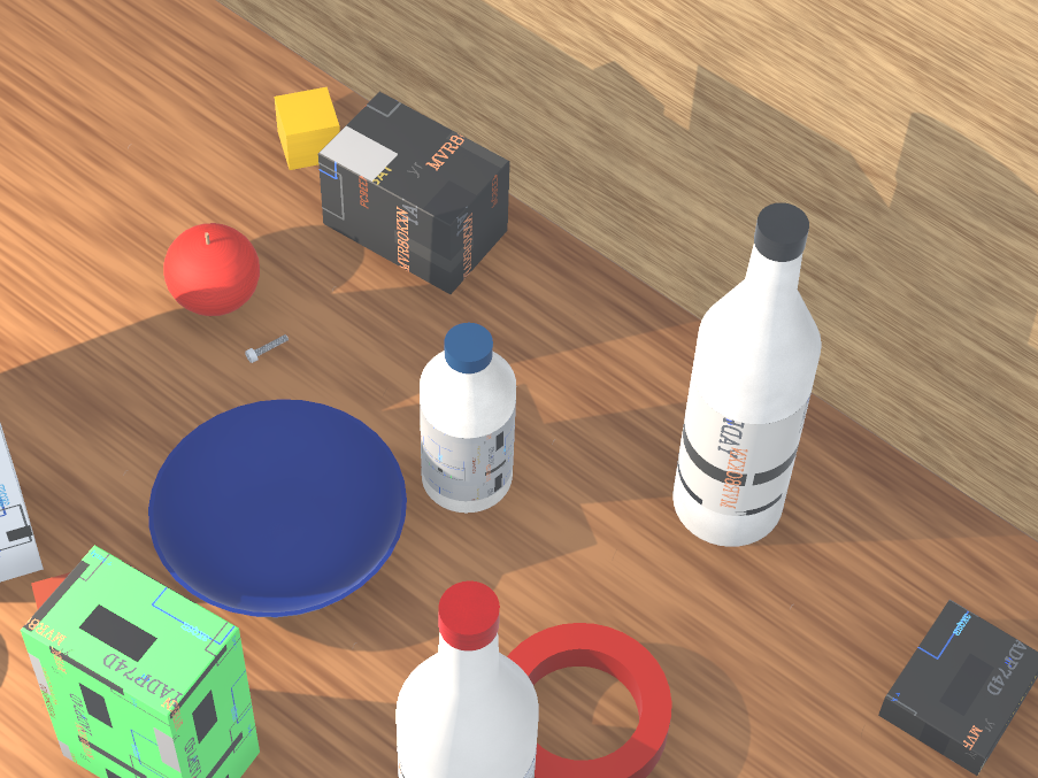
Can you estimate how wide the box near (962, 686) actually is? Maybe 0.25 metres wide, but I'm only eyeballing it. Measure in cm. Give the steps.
Distance from the camera: about 136.1 cm
Endpoints: (912, 656), (1012, 716)
Size in the image = sqrt((1012 - 912)^2 + (716 - 656)^2) = 117 px
Focal length: about 2140 px
Physical size = distance from the camera * size in the image / focal length = 136.1 * 117 / 2140 = 7.4 cm
